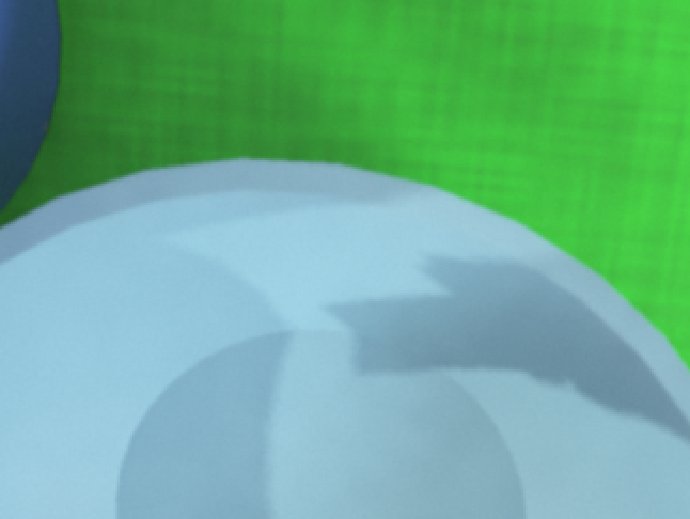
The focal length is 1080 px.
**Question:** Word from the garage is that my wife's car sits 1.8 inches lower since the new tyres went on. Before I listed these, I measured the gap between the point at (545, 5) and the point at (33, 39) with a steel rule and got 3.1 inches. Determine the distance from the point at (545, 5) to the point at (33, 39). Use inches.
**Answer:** Straight line: 3.1 inches.

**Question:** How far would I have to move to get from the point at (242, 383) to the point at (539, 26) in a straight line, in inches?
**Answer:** 3.1 inches

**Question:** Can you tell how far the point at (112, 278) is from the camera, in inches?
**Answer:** Depth: 6.6 inches.

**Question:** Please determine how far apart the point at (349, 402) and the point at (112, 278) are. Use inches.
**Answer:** It comes to 1.8 inches.

